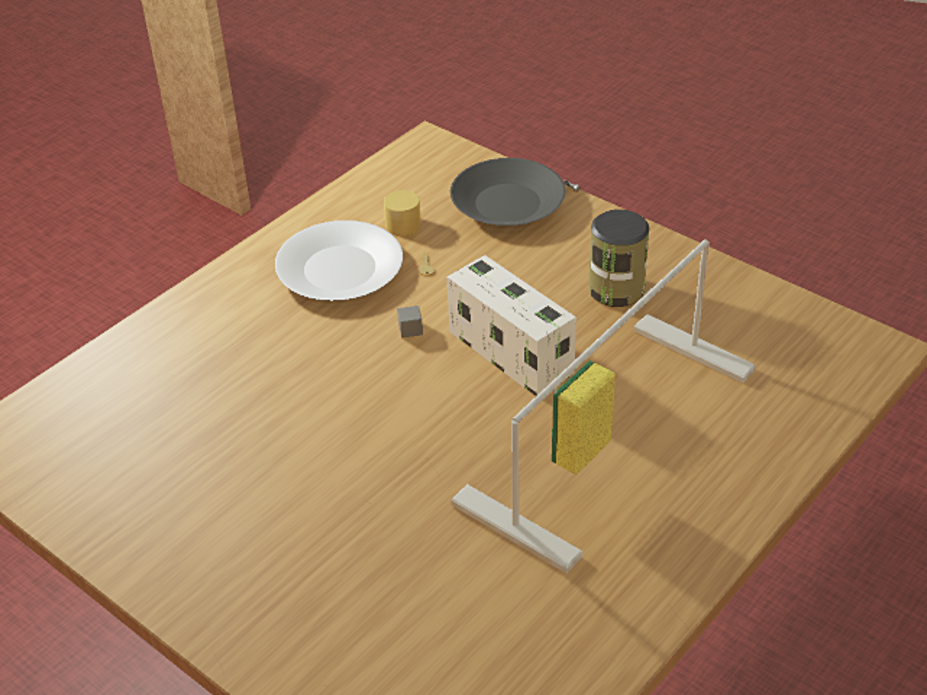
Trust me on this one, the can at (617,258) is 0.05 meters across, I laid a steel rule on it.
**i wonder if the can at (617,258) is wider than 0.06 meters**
No

